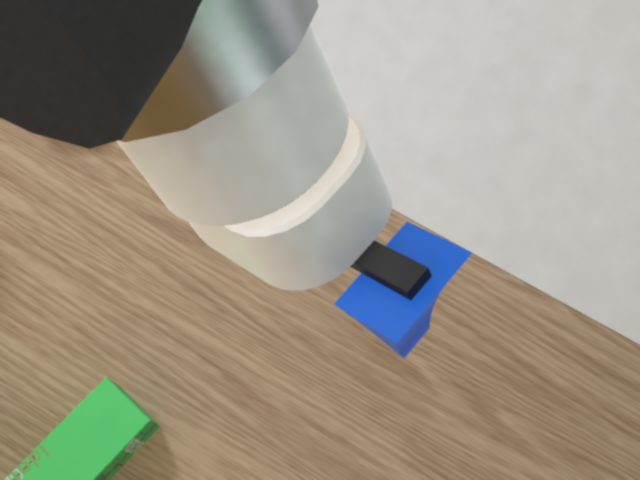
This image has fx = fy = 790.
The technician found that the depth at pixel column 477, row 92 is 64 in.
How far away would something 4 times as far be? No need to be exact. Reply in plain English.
That comes to 256 in.
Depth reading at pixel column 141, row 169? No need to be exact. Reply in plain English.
The camera is 10 in from pixel column 141, row 169.
